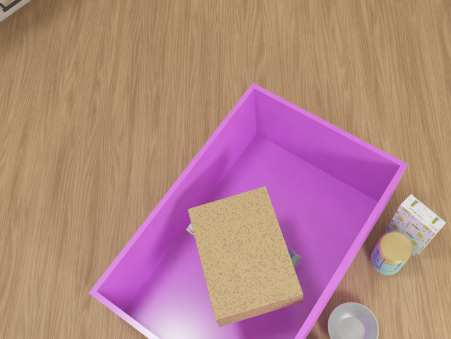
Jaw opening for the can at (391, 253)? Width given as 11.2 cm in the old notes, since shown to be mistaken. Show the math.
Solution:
Depth ≈ 117.7 cm
Edge pixels: (377, 243), (404, 263)
Span in the image = √((404 - 377)² + (263 - 243)²) = 34 px
Focal length ≈ 530 px
Physical span = depth × span in the image / focal length = 117.7 × 34 / 530 = 7.6 cm
